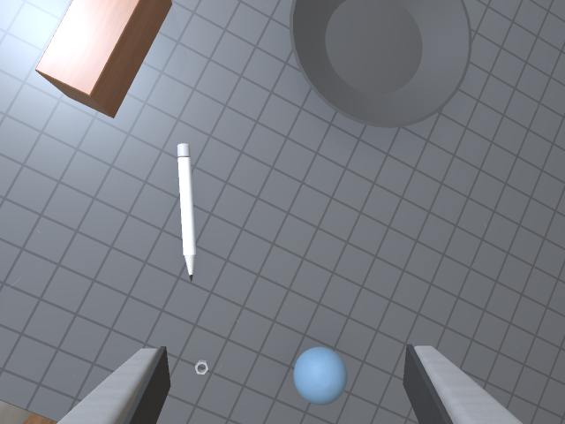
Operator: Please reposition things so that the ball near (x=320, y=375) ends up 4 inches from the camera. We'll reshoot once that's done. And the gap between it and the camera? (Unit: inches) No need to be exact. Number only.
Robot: 11
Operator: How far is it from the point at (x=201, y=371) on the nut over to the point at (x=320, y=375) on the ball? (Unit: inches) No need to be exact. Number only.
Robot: 4
